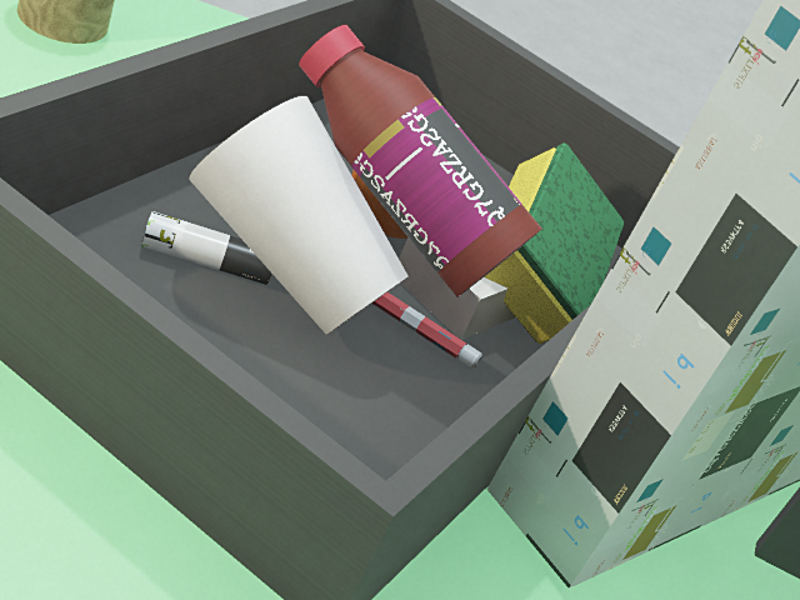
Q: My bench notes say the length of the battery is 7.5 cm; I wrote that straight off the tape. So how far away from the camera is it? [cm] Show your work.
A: Real size = 7.5 cm (as stated)
Endpoints: (147, 228), (263, 265)
Size in pixels = sqrt((263 - 147)^2 + (265 - 228)^2) = 122 px
Focal length ≈ 1280 px
Depth = focal length * real size / size in pixels = 1280 * 7.5 / 122 = 78.7 cm
